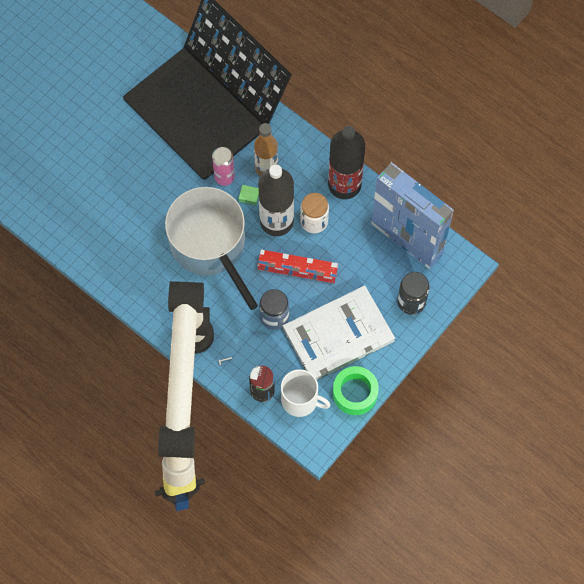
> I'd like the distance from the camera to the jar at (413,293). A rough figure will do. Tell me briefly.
I'd estimate 3.9 m.
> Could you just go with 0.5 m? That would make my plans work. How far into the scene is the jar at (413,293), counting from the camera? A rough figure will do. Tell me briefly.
Close to 3.9 m.
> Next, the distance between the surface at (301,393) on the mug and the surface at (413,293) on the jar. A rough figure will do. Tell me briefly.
Approximately 0.4 m.
